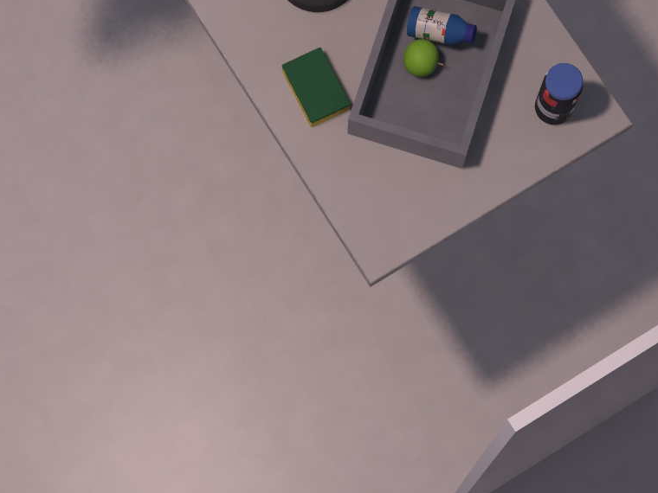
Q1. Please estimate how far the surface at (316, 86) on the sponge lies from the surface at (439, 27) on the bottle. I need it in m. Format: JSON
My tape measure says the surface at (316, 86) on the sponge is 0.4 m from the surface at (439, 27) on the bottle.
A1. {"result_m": 0.4}

